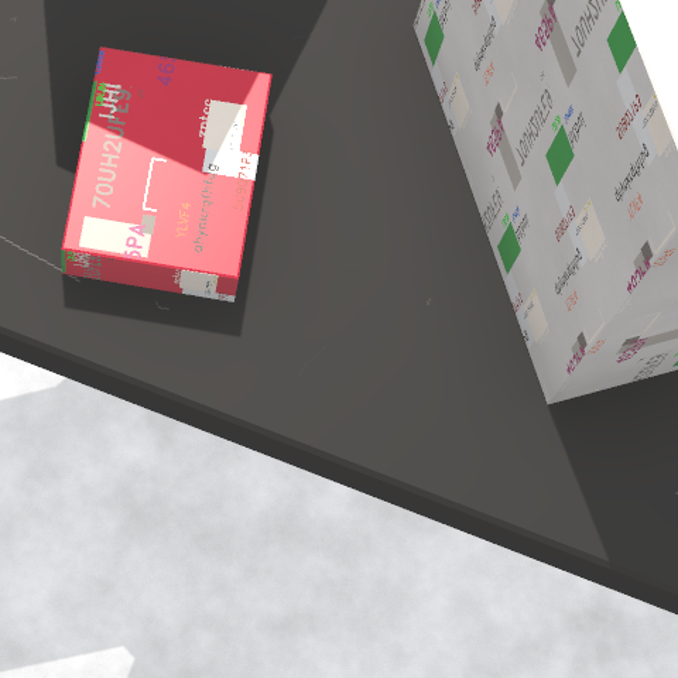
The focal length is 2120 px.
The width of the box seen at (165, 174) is 64 millimetres.
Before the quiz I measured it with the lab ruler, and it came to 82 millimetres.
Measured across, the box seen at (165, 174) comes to 82 millimetres.
